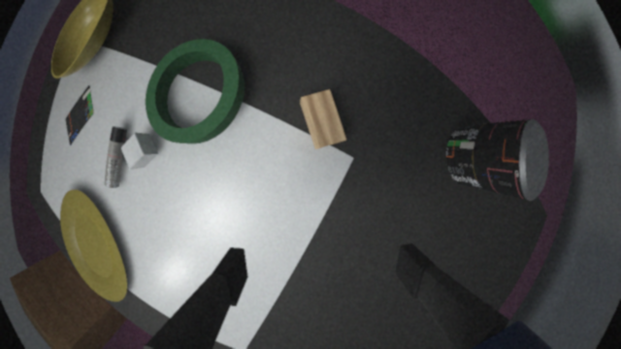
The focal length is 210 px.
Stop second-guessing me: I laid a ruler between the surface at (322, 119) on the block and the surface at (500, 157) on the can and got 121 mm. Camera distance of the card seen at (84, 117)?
about 119 mm
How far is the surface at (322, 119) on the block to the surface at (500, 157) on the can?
121 mm
